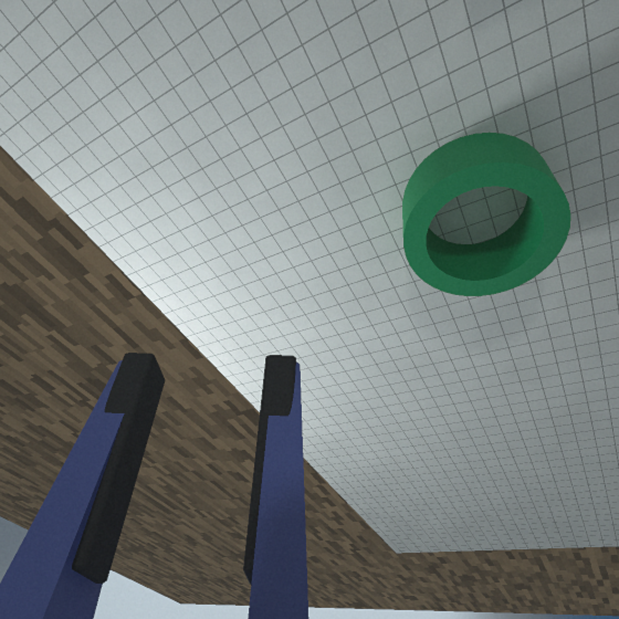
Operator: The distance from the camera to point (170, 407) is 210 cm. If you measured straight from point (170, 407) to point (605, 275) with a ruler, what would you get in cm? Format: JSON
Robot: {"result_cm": 204}
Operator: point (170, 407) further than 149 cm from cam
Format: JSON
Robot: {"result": true}
